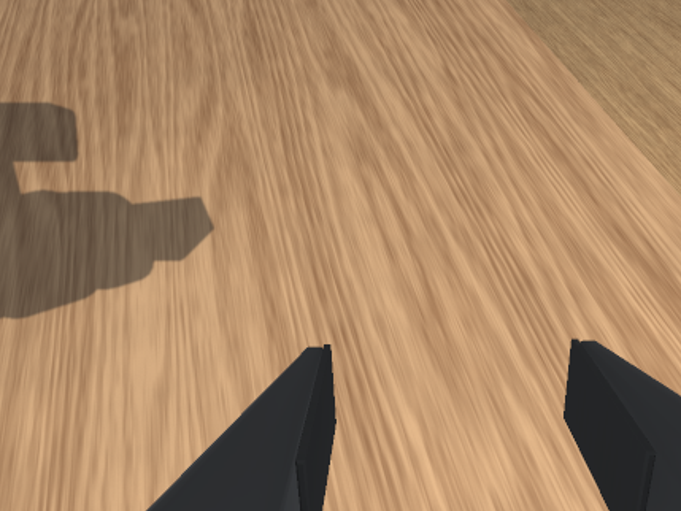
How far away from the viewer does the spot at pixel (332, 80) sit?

Roughly 46.7 cm.

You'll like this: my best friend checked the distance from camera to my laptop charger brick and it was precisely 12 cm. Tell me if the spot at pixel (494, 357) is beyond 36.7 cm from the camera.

No.

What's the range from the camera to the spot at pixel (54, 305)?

35.2 cm, roughly.

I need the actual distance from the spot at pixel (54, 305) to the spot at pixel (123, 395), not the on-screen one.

My estimate is 8.7 cm.

